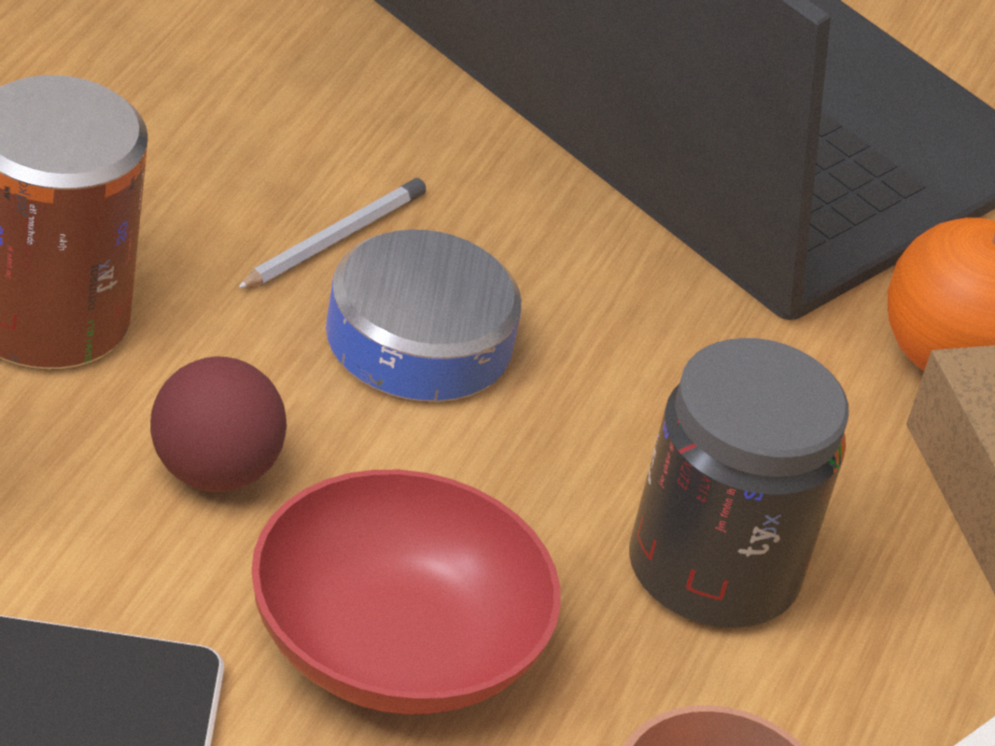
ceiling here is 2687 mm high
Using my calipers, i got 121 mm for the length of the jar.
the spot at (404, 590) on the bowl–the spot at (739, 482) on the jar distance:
149 mm
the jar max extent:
121 mm
